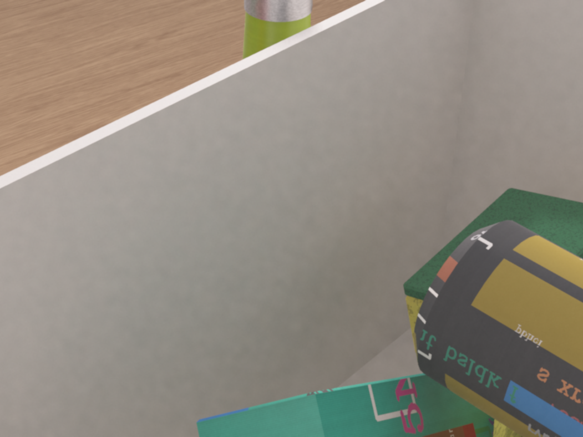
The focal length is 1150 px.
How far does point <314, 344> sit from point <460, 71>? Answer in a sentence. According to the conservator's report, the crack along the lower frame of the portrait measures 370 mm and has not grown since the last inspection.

From point <460, 71> to point <314, 344> it is 156 mm.

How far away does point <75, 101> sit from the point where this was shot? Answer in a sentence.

The depth of point <75, 101> is 2813 mm.

